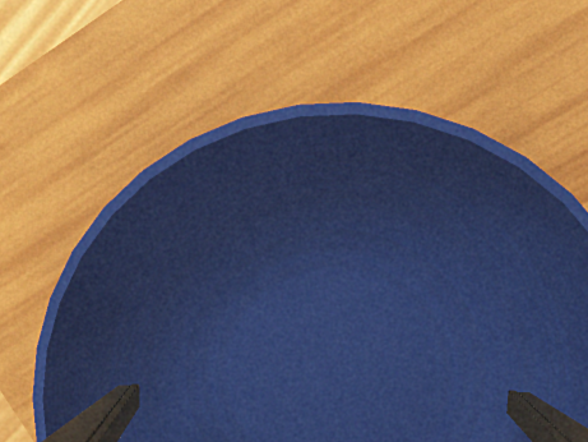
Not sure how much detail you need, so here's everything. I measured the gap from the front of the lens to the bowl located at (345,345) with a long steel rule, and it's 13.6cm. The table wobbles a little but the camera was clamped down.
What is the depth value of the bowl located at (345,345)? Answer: 13.6cm
